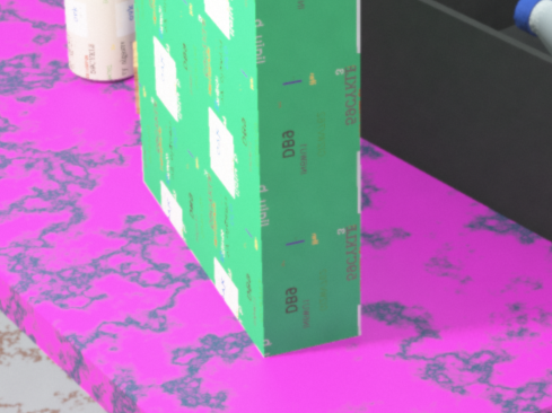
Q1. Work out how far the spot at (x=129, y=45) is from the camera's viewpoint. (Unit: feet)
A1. 5.4 feet

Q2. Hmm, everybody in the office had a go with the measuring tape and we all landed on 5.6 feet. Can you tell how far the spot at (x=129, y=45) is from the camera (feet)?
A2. 5.6 feet

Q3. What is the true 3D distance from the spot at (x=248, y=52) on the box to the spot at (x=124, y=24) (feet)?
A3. 1.3 feet

